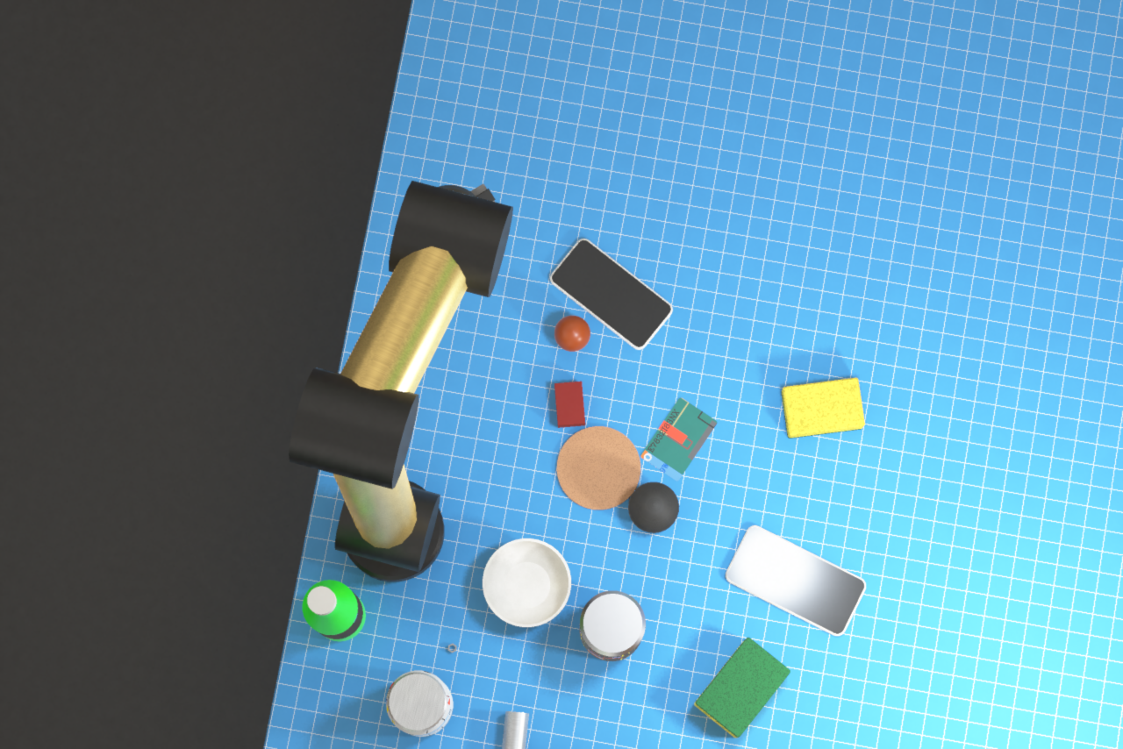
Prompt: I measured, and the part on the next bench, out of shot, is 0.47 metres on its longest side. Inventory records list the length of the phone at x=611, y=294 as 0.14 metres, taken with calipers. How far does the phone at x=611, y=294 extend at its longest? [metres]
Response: 0.14 metres

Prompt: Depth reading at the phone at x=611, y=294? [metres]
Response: approximately 3.08 metres

